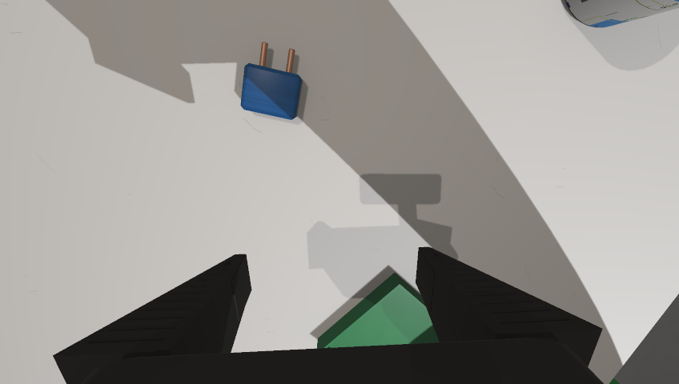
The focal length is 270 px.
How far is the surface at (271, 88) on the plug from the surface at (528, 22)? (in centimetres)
19.6
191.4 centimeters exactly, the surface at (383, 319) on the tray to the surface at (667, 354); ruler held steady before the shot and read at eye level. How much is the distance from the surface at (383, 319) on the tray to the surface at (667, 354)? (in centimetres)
191.4
